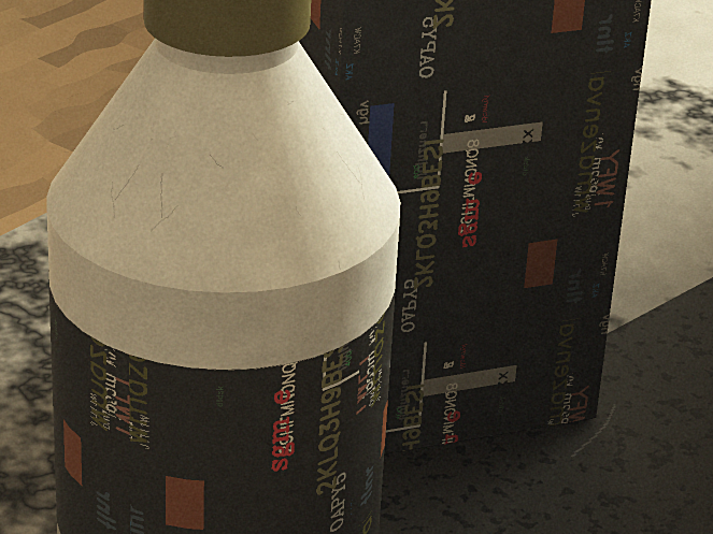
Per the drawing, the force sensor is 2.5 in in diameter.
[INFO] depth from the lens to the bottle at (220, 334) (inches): 14.3
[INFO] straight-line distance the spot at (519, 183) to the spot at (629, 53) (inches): 1.6
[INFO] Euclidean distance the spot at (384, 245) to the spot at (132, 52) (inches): 87.4
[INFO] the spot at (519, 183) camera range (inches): 19
